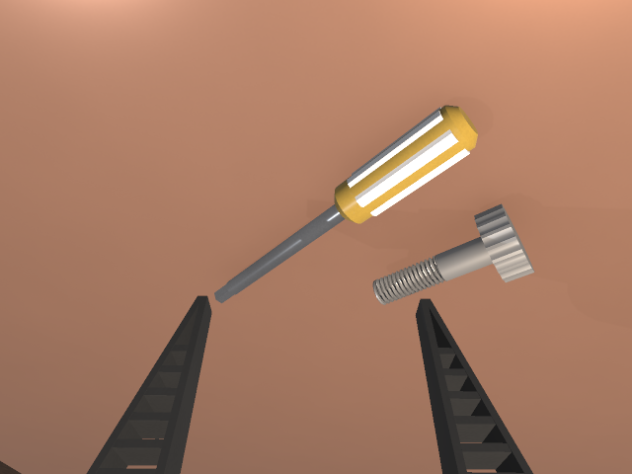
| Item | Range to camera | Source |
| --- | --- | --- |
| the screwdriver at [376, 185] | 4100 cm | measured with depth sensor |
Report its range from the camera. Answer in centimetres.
About 15 cm, going by the photo. Is 4100 cm a typo?

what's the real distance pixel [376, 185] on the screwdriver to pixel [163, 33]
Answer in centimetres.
approximately 8.3 cm

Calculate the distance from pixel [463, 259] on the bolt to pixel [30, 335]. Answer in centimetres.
approximately 24.4 cm

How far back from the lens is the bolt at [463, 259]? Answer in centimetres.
approximately 17.1 cm

